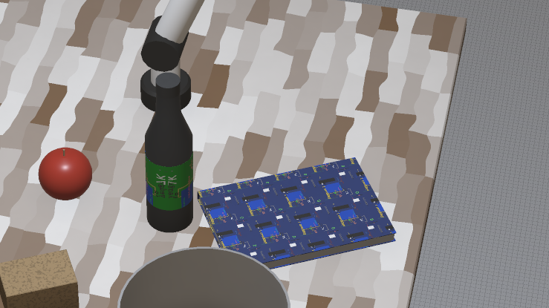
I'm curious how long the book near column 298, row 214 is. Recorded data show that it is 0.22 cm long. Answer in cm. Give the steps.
0.22 cm can't be right, so I'll go by the picture.
Distance from the camera ≈ 252.9 cm
Edges: (213, 234), (377, 199)
Size in the image = √((377 − 213)² + (234 − 199)²) = 168 px
Focal length ≈ 1980 px
Actual size = distance from the camera × size in the image ÷ focal length = 252.9 × 168 ÷ 1980 = 21.5 cm
